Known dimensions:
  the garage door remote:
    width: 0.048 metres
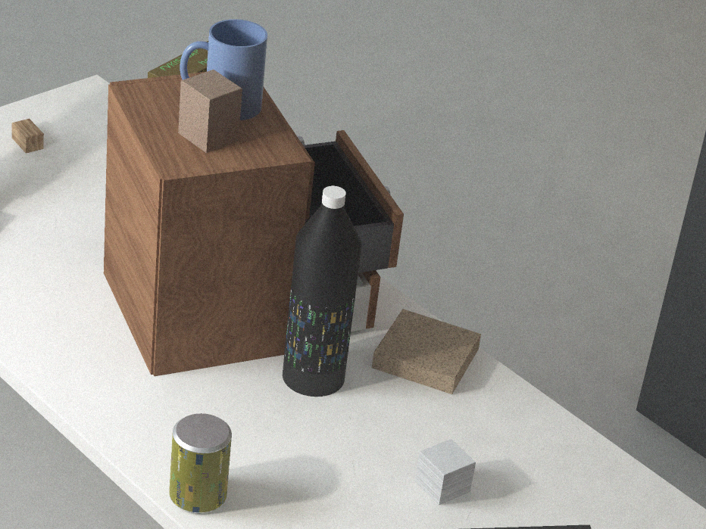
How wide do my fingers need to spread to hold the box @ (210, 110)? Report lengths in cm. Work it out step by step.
Depth ≈ 237.8 cm
Edges: (180, 109), (240, 112)
Size in the image = √((240 − 180)² + (112 − 109)²) = 60 px
Focal length ≈ 1810 px
Actual size = depth × size in the image ÷ focal length = 237.8 × 60 ÷ 1810 = 7.9 cm
